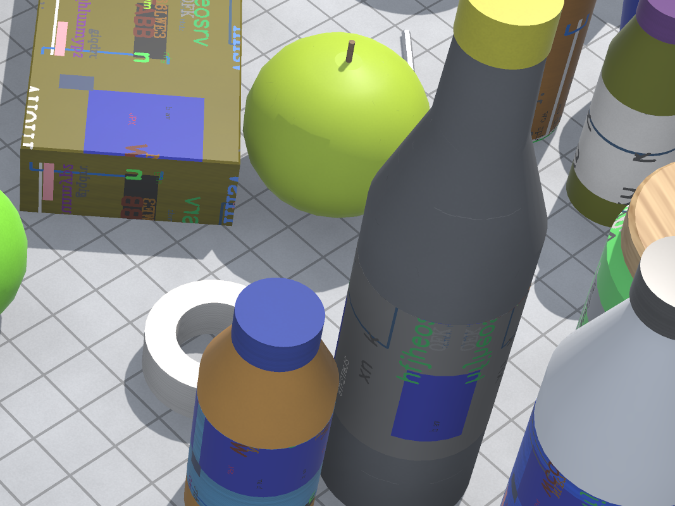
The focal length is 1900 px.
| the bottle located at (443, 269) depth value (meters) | 0.602 |
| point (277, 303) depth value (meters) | 0.627 |
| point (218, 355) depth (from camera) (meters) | 0.638 |
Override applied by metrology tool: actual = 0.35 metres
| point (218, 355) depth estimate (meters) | 0.35 |
